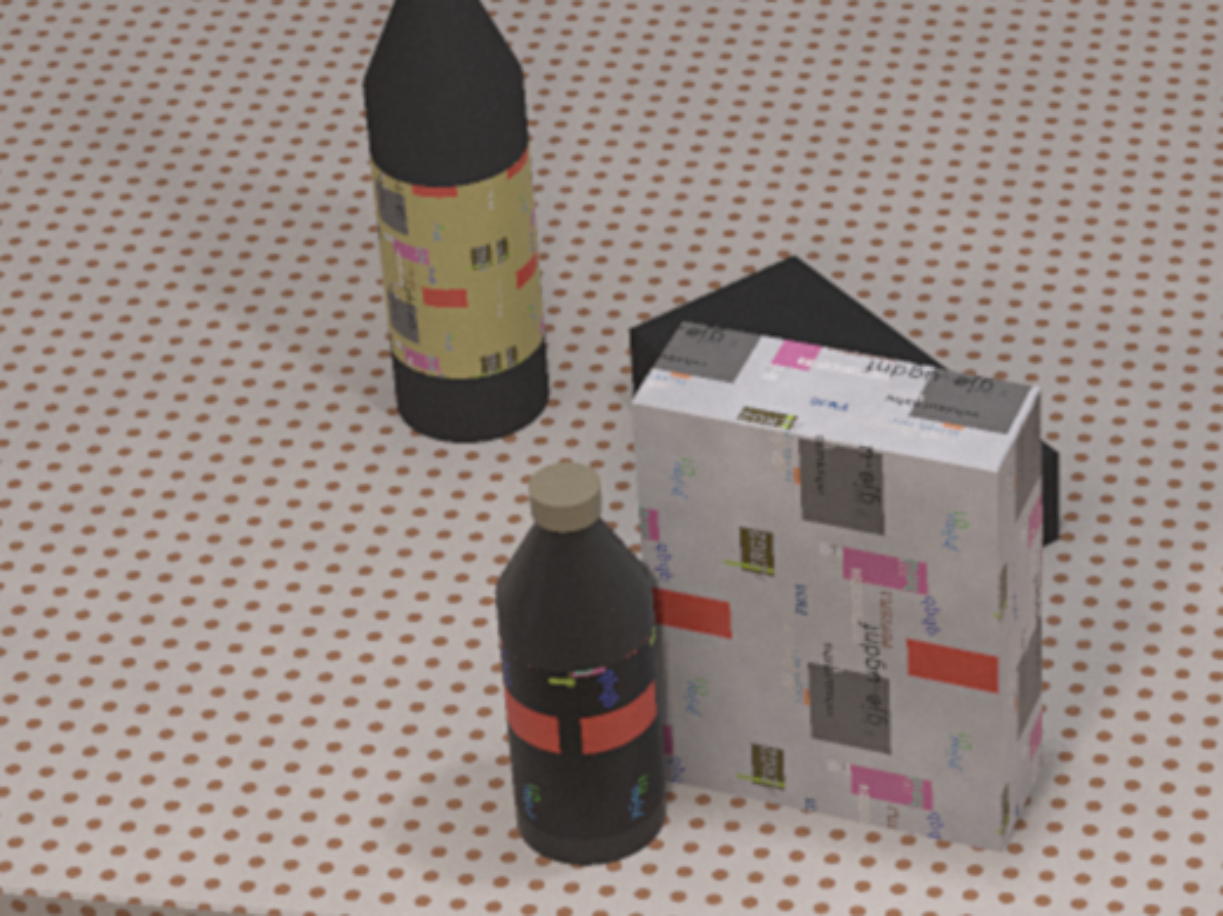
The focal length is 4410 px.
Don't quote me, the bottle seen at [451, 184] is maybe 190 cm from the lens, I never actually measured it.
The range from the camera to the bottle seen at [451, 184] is 206 cm.
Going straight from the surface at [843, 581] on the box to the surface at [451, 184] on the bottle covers 33 cm.
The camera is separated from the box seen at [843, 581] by 184 cm.
